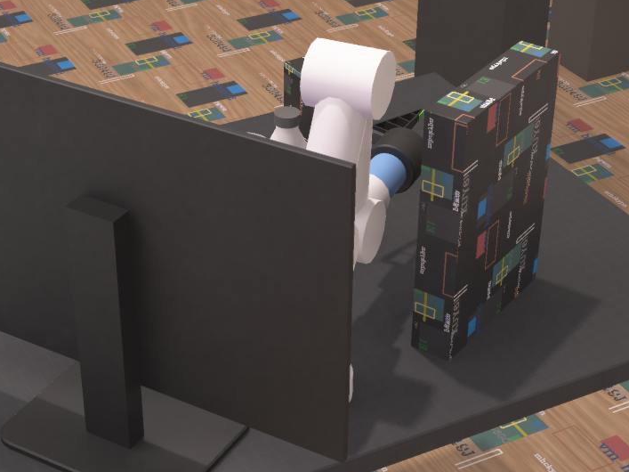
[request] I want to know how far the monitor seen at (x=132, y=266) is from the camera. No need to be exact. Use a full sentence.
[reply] Along the camera's viewing axis, the monitor seen at (x=132, y=266) is 5 ft out.
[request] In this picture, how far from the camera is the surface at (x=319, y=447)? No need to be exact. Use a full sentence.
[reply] The camera is separated from the surface at (x=319, y=447) by 5 ft.
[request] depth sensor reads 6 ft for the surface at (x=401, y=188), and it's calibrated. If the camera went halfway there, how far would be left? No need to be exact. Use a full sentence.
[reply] That would be 3 ft.
